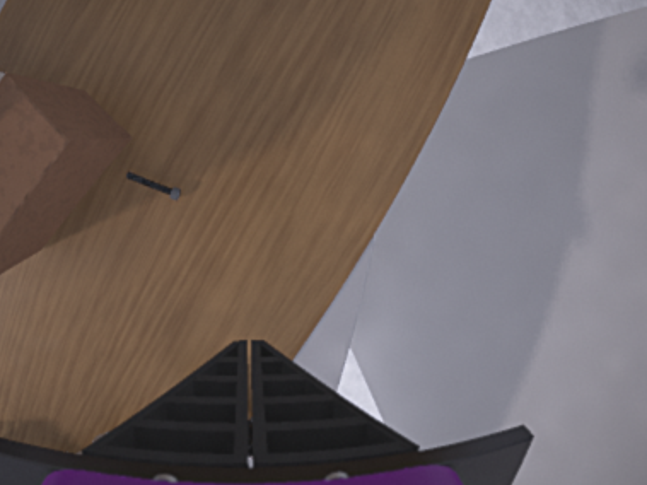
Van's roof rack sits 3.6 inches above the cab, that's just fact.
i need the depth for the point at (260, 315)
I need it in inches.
Estimated at 8.5 inches.
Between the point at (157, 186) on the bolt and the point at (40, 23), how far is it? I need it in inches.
That's roughly 4.5 inches.
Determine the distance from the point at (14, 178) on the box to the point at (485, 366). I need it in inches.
The distance is about 26 inches.
